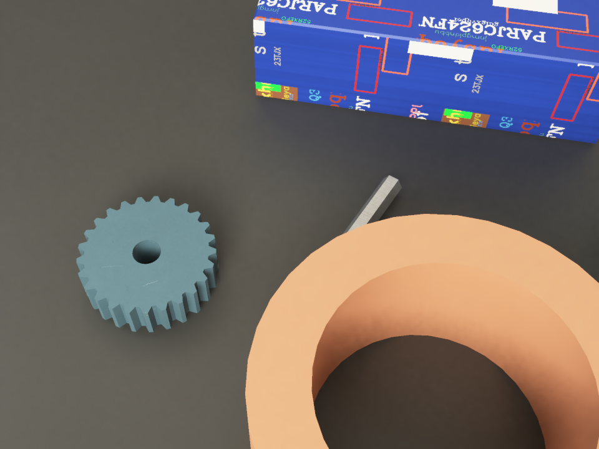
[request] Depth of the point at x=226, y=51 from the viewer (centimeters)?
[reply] approx. 33.8 cm
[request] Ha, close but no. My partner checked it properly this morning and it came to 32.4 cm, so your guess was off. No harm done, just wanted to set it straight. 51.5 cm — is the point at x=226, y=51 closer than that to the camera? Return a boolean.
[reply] true
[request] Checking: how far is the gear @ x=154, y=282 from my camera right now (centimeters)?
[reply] approx. 24.5 cm
